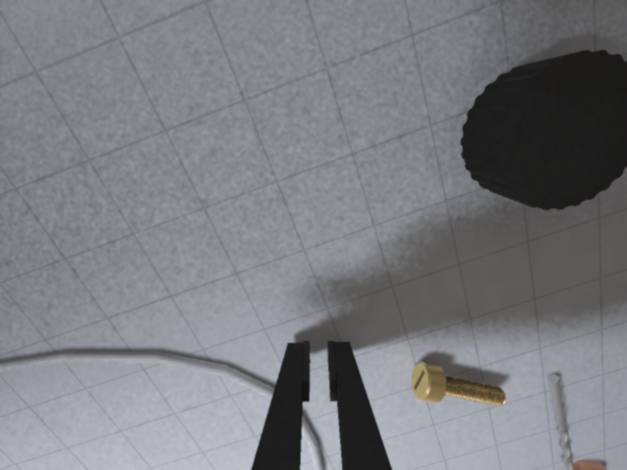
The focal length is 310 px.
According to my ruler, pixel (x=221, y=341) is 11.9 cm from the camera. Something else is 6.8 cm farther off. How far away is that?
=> 18.7 cm
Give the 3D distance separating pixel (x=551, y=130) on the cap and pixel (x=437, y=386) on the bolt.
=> about 9.1 cm
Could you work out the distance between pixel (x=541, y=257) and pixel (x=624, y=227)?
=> about 3 cm
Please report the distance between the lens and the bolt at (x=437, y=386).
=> about 11.6 cm
